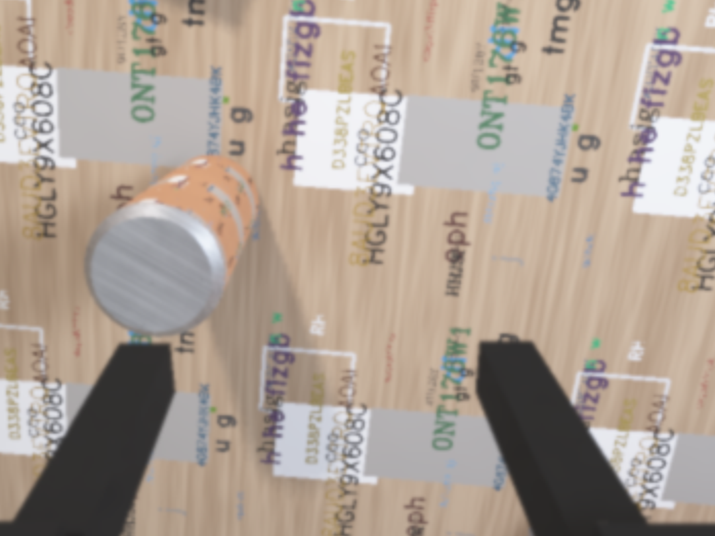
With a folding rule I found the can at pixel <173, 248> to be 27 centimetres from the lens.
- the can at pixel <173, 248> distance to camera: 27 centimetres.
